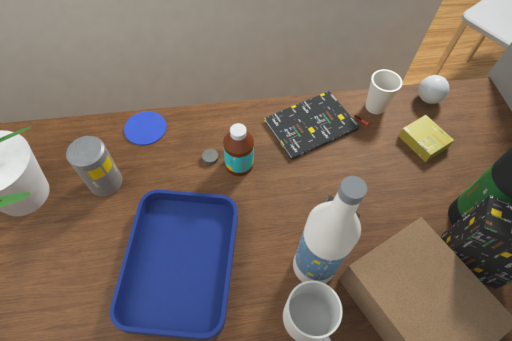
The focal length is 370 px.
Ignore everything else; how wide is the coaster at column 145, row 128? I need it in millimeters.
92 millimeters
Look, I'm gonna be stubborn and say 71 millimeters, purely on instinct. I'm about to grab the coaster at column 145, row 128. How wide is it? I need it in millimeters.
92 millimeters
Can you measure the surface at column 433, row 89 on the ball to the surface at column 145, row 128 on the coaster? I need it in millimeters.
655 millimeters
